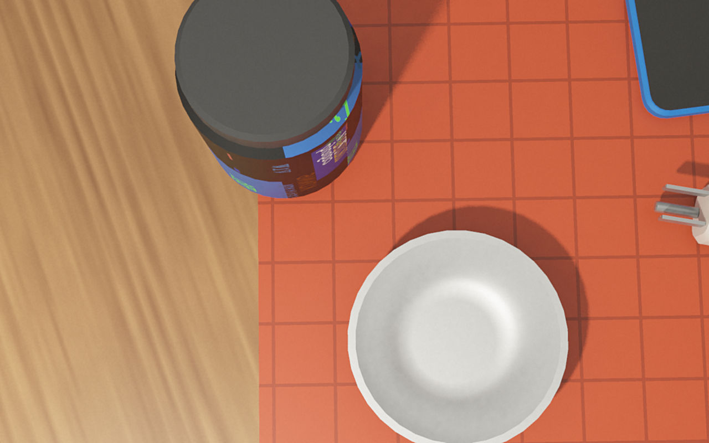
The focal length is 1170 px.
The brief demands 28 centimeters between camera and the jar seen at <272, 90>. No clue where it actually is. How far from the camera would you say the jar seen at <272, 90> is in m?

0.386 m

